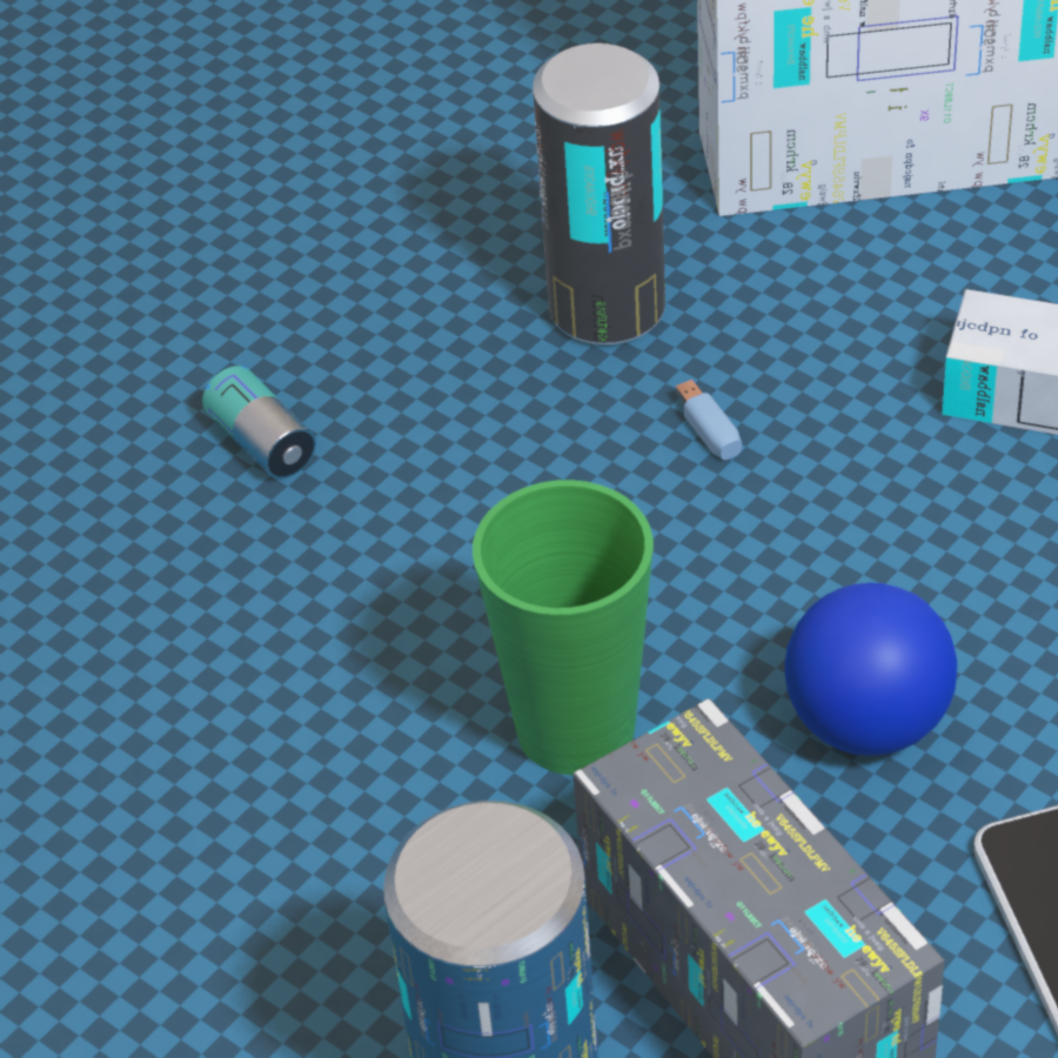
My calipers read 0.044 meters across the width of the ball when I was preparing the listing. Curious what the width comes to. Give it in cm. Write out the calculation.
True size ≈ 4.4 cm (your figure)
There's nothing to calculate: the width is 4.4 cm.
